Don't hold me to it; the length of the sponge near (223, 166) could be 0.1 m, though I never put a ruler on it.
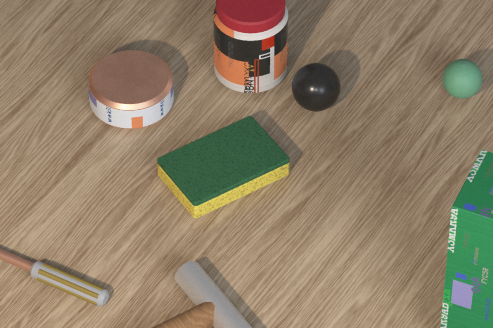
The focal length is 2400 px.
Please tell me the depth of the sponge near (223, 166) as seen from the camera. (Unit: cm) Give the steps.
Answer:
Actual size ≈ 11.4 cm
Endpoints: (171, 190), (275, 141)
Apparent size = √((275 − 171)² + (190 − 141)²) = 115 px
Depth = focal length × actual size / apparent size = 2400 × 11.4 / 115 = 237.9 cm
